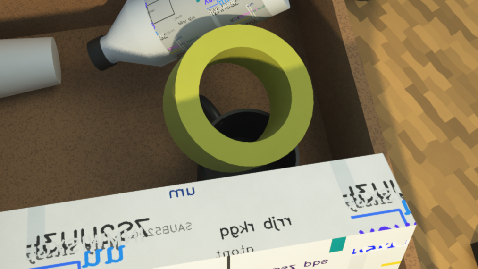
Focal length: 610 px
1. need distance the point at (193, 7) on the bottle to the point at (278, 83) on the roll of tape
Taking depth into account, the point at (193, 7) on the bottle and the point at (278, 83) on the roll of tape are 9.4cm apart.
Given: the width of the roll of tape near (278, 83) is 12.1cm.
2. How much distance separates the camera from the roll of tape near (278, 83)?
The range from the camera to the roll of tape near (278, 83) is 50.5cm.
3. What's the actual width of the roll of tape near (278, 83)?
The width of the roll of tape near (278, 83) is 12.1cm.
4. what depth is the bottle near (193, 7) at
Measured from the camera, the bottle near (193, 7) is 49.9cm away.
